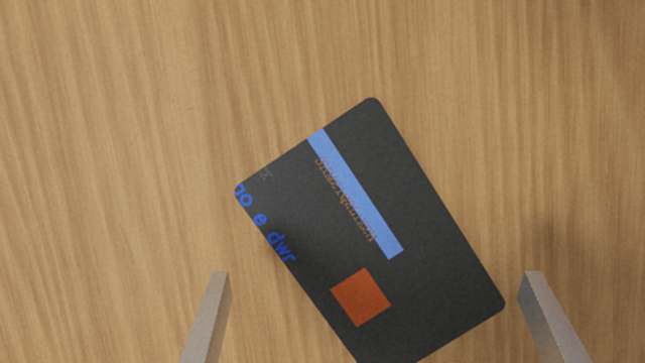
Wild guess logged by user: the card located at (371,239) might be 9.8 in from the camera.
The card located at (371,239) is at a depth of 6.1 in.
